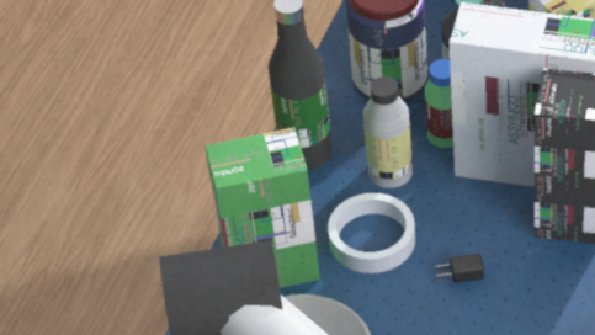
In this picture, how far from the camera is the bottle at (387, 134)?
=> Approximately 8.5 ft.
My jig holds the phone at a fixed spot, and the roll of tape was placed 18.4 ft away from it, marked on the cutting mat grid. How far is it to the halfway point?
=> 9.2 ft.
